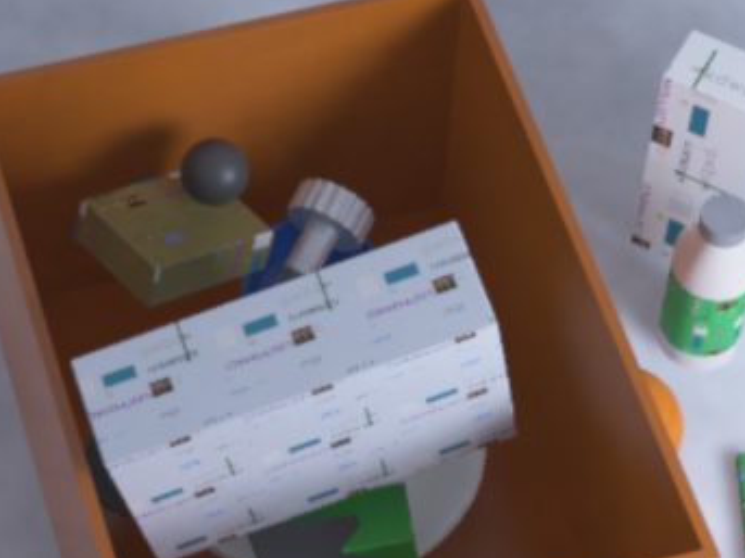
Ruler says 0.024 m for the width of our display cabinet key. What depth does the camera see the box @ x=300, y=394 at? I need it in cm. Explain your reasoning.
Real size ≈ 20.8 cm
Edge pixels: (105, 466), (495, 324)
Size in the image = √((495 − 105)² + (466 − 324)²) = 415 px
Focal length ≈ 2920 px
Distance = focal length × real size ÷ size in the image = 2920 × 20.8 ÷ 415 = 146.4 cm
